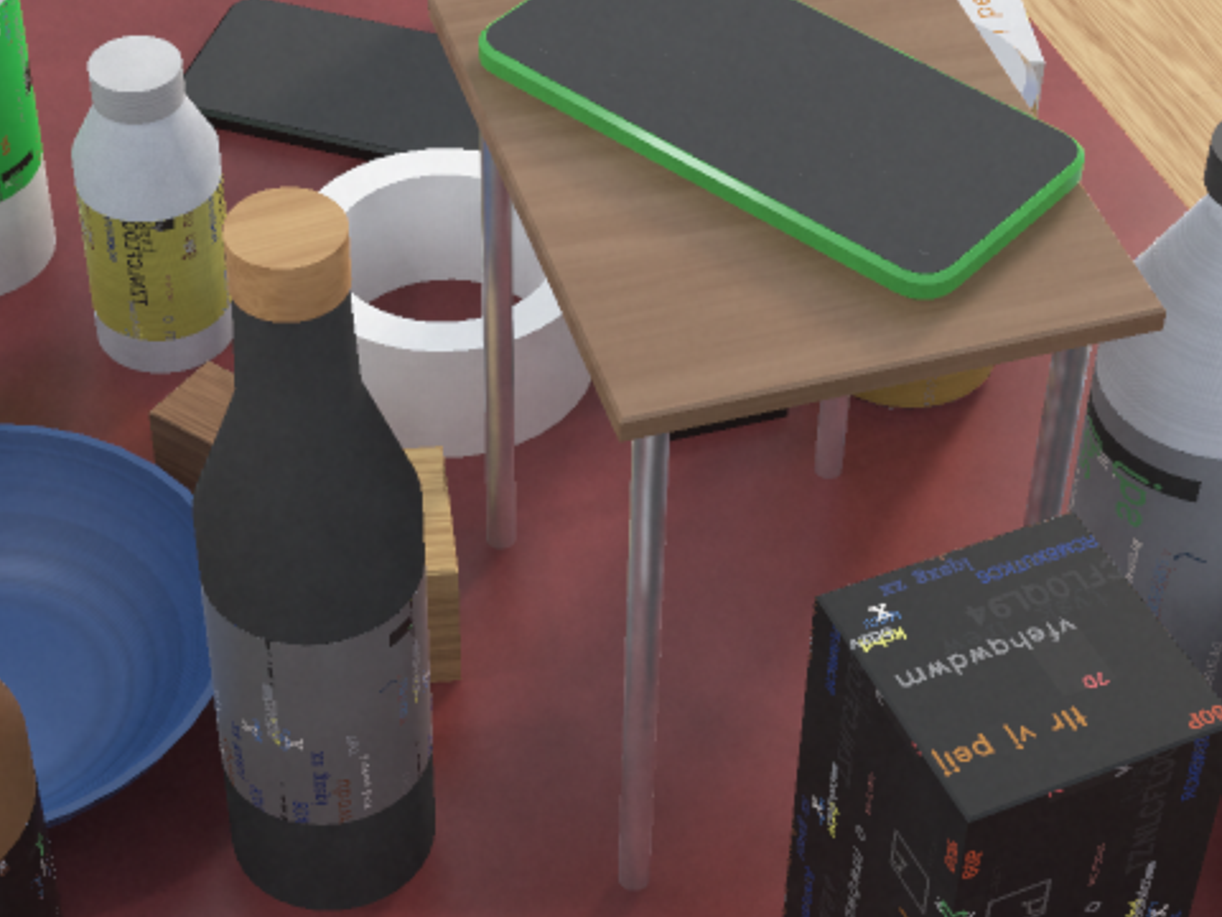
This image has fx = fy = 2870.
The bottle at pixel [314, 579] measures 5.8 centimeters across.
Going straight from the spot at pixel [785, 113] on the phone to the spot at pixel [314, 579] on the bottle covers 17.1 centimeters.
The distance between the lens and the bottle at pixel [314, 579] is 72.8 centimeters.
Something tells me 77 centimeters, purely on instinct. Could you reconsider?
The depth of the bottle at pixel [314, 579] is 72.8 centimeters.
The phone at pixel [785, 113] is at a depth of 74.7 centimeters.
